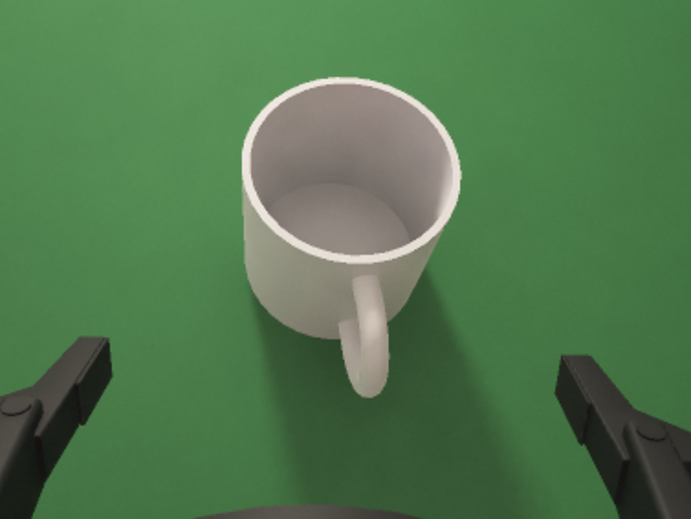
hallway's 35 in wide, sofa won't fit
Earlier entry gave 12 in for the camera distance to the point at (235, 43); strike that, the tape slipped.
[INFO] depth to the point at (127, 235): 12.5 in
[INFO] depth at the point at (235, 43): 14.8 in
